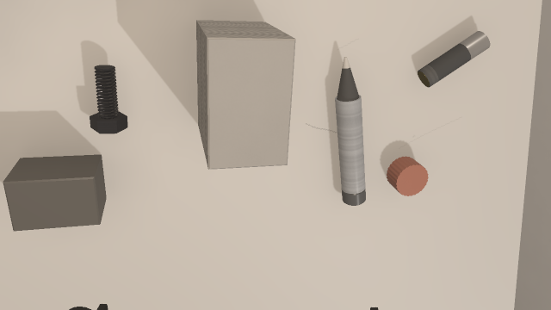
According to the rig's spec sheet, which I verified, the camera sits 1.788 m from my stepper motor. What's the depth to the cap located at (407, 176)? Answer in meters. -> Around 0.327 m
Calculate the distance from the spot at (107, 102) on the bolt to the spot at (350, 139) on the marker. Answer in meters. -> Around 0.159 m
